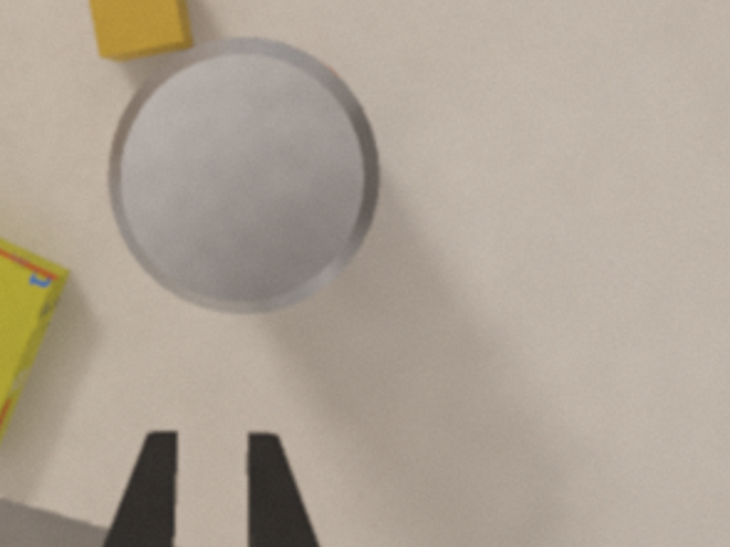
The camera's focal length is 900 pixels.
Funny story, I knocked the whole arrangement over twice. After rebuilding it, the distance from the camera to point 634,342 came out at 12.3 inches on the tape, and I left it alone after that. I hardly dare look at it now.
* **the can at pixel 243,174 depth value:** 7.4 inches
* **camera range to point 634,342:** 12.3 inches
